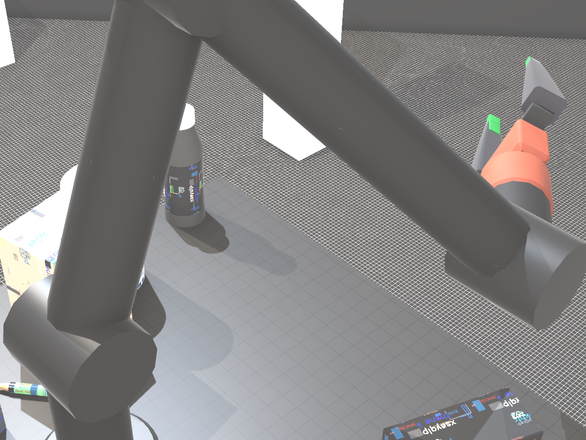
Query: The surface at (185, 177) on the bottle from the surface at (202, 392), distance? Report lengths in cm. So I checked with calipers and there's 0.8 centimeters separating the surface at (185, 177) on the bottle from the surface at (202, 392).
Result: About 23.3 centimeters, going by the photo. Is 0.8 centimeters a typo?
